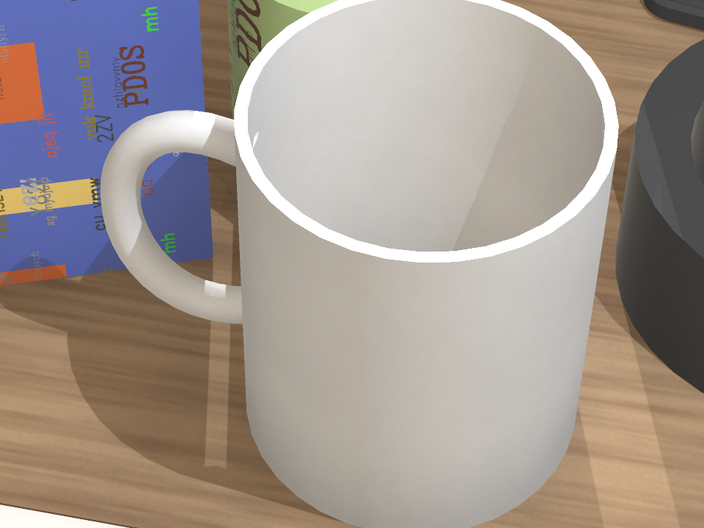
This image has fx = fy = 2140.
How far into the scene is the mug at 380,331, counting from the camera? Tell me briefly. 47 cm or so.
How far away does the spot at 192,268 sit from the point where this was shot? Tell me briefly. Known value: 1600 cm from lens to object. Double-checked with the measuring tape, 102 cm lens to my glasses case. Roughly 59 cm. The 1600 cm figure must have the wrong number or unit.
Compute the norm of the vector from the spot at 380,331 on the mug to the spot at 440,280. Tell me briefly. The distance is about 2 cm.
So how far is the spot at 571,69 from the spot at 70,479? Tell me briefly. 16 cm
